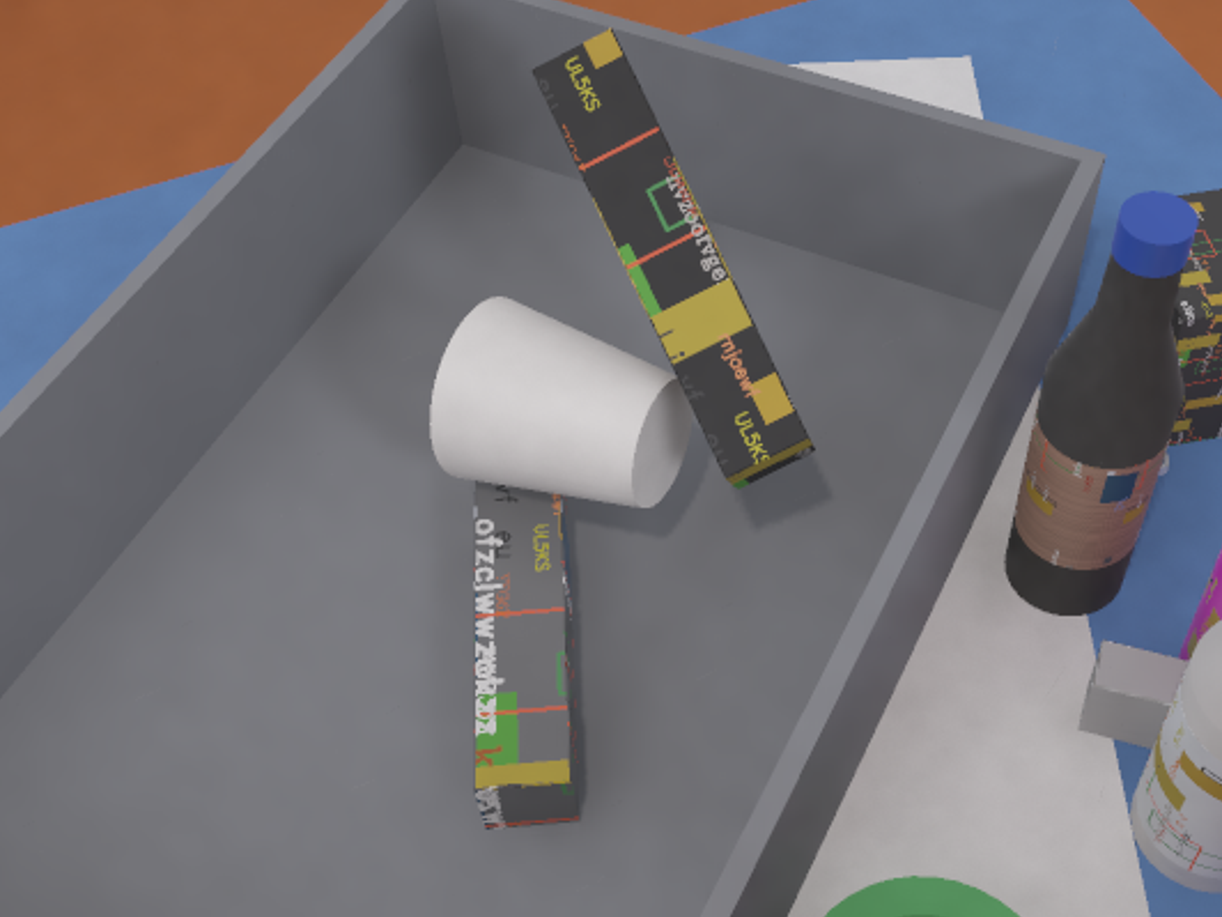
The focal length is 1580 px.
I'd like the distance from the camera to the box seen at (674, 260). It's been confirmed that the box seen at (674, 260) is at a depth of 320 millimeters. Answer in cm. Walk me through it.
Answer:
Distance from the camera = 32.0 cm (your figure)
Answer: 32.0 cm
